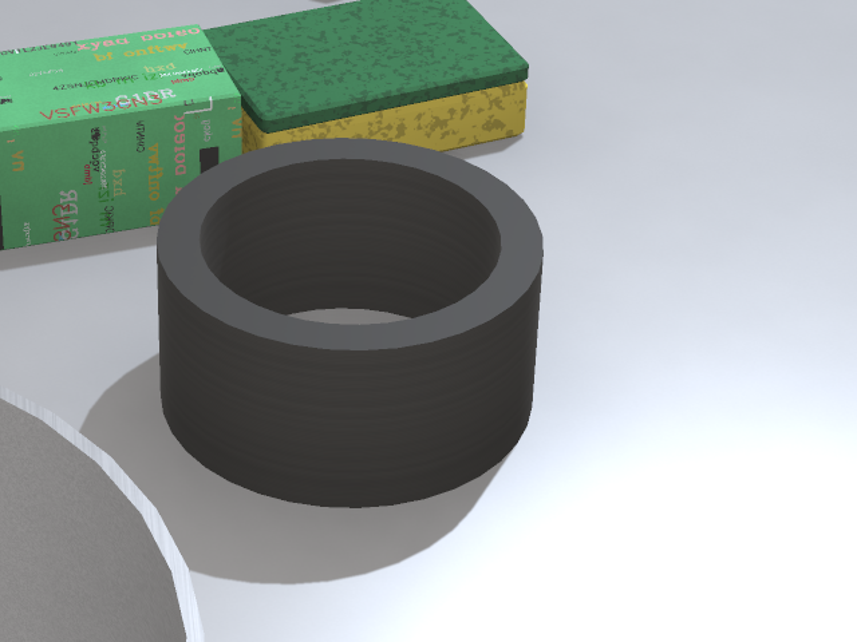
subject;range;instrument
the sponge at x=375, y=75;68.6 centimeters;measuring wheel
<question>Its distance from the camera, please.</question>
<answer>68.6 centimeters</answer>
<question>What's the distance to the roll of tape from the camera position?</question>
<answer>55.7 centimeters</answer>
